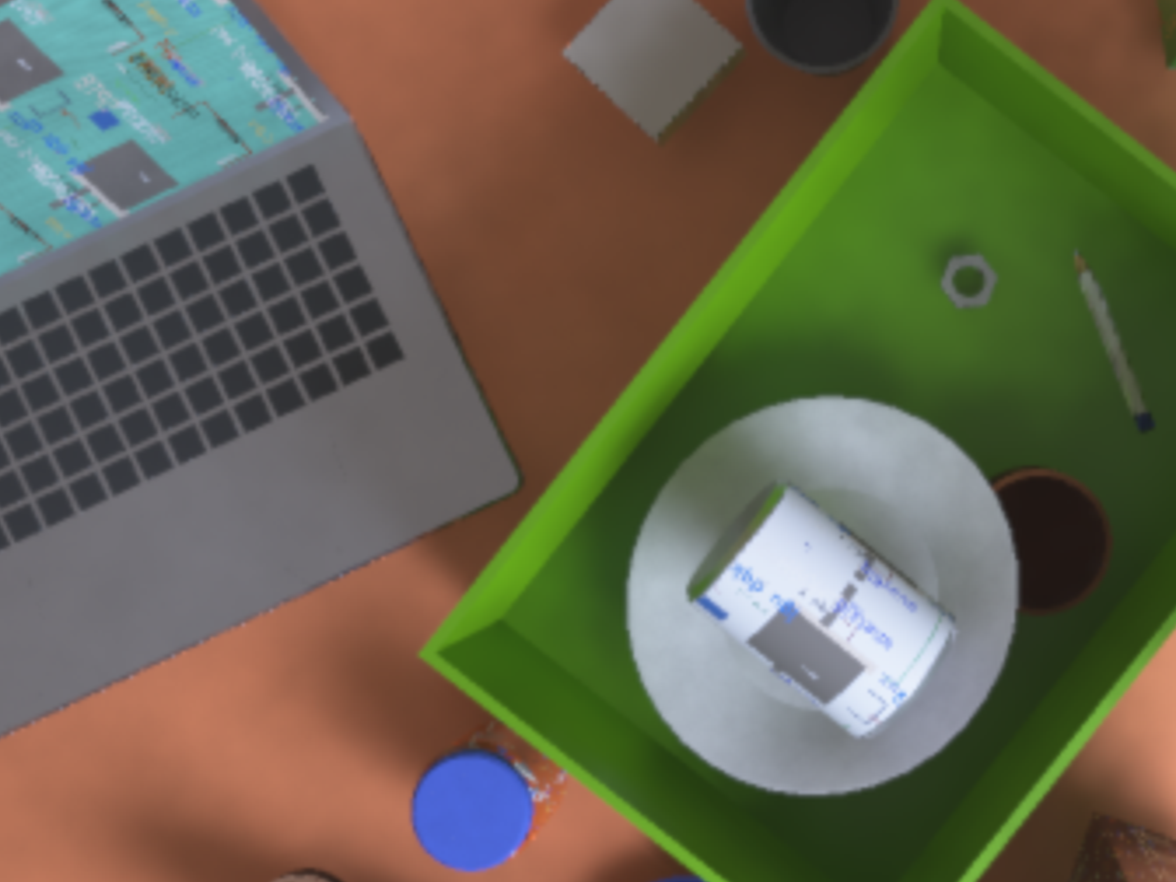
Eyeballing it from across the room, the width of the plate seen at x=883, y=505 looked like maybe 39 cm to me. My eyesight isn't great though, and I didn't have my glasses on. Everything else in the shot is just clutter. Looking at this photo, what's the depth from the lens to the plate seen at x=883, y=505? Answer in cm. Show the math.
Actual span ≈ 19.3 cm
Opposite edges: (680, 736), (960, 457)
Span in pixels = sqrt((960 - 680)^2 + (736 - 457)^2) = 395 px
Focal length ≈ 2260 px
Distance = focal length * actual span / span in pixels = 2260 * 19.3 / 395 = 110.4 cm
